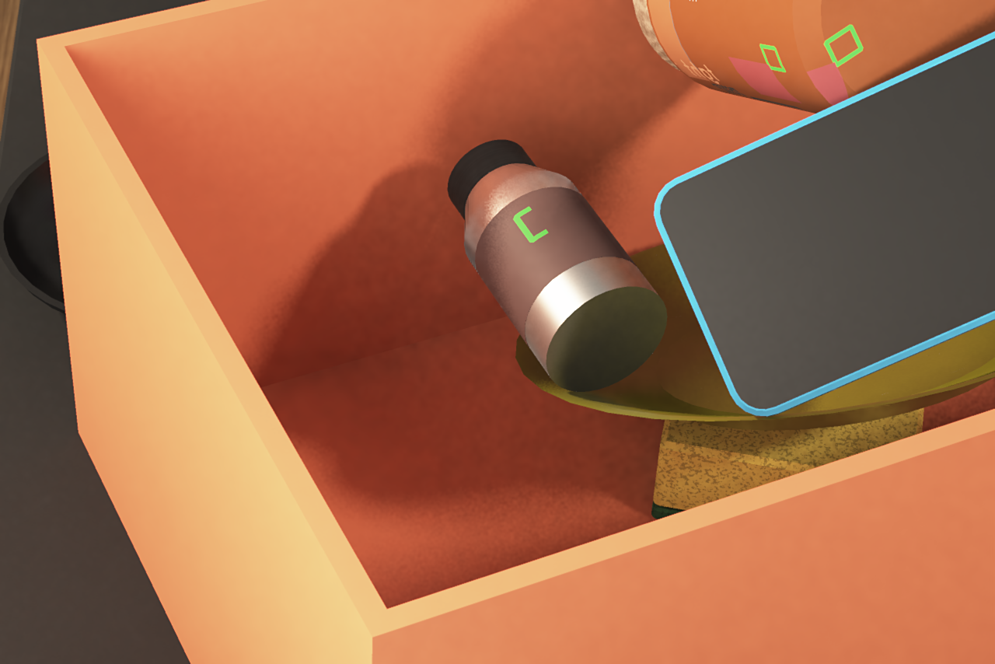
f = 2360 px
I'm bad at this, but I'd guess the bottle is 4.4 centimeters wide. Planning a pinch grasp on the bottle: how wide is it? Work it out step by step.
Distance ≈ 74.9 cm
Opposite edges: (497, 301), (603, 222)
Size in the image = √((603 - 497)² + (301 - 222)²) = 132 px
Actual size = distance · size in the image / focal length = 74.9 · 132 / 2360 = 4.2 cm
